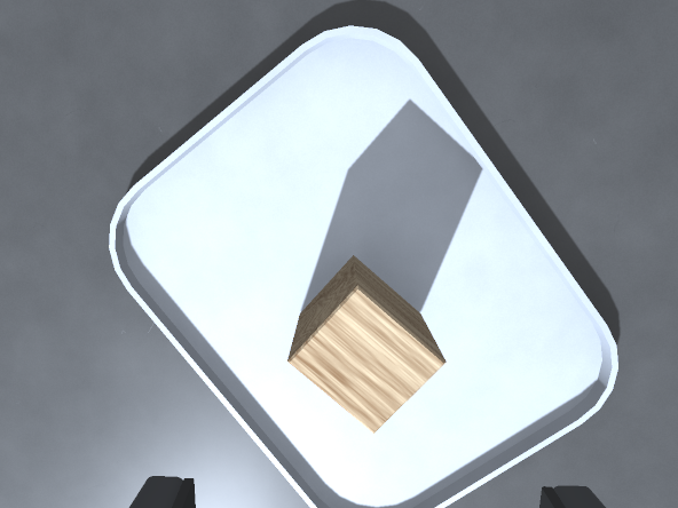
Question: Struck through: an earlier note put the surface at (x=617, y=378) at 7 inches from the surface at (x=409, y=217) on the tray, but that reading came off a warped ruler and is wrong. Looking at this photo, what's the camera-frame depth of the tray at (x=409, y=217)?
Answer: 10 inches

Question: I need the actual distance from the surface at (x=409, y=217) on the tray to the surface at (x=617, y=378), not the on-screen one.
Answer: 6 inches

